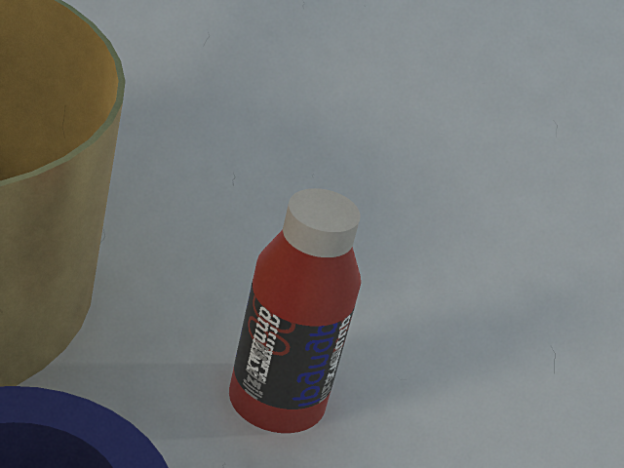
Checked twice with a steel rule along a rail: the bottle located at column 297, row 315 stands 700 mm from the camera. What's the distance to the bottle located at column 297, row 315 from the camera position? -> 700 mm
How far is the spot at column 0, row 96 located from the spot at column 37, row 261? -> about 209 mm
